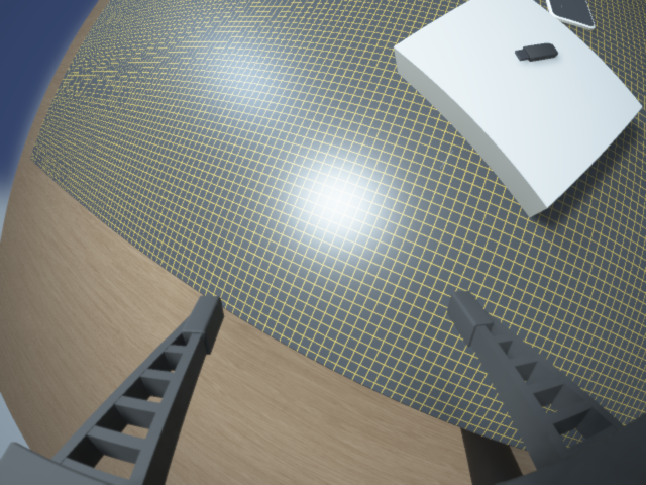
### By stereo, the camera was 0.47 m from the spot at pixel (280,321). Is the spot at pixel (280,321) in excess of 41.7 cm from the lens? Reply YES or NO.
YES

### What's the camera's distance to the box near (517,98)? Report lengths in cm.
32.7 cm

